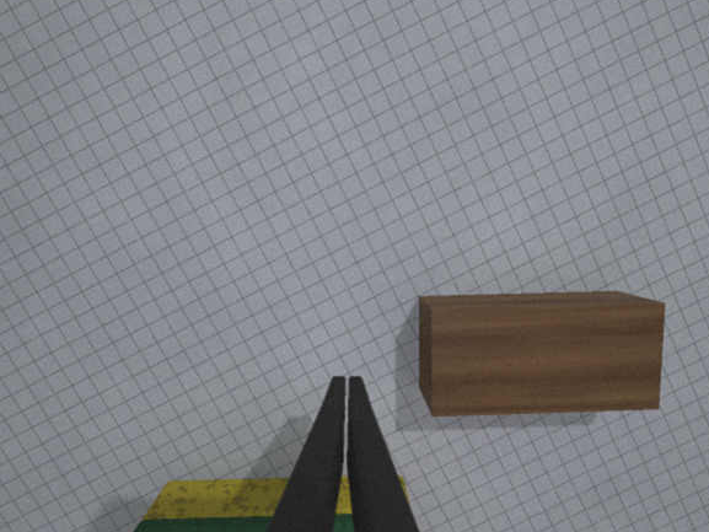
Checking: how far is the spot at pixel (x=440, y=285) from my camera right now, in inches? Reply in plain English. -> Somewhere near 6.4 in.
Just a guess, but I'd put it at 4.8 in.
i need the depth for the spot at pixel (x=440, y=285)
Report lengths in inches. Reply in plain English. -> 6.4 in from the camera.
